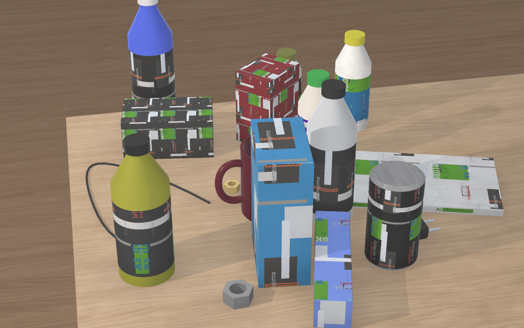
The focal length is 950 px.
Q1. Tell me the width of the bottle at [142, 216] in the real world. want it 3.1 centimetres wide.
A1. about 6.7 centimetres

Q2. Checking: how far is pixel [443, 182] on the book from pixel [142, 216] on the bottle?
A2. about 45.4 centimetres

